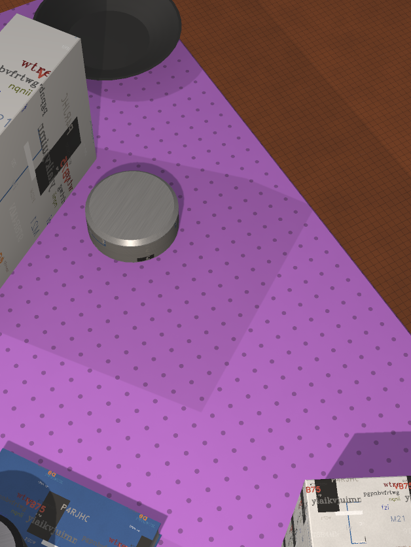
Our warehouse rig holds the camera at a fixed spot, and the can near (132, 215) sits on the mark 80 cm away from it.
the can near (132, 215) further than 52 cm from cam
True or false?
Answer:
True.
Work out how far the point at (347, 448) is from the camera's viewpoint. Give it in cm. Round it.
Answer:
73 cm.
